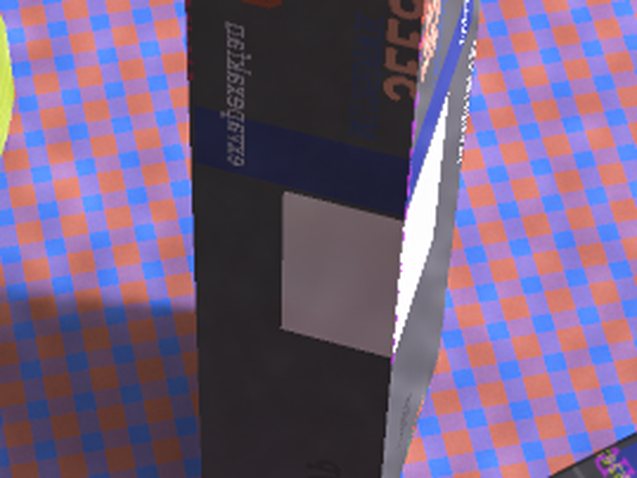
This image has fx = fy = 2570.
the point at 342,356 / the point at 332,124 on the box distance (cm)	6.9
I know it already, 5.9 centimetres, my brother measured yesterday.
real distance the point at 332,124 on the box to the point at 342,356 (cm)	5.9
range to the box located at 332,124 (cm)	34.7
